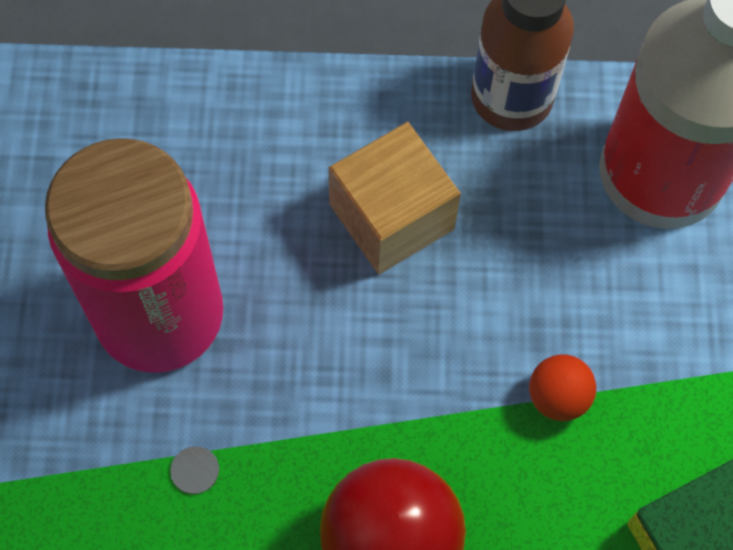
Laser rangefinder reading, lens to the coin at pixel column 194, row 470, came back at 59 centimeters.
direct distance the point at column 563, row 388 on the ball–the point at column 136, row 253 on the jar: 19 centimeters
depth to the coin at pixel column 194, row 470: 59 centimeters
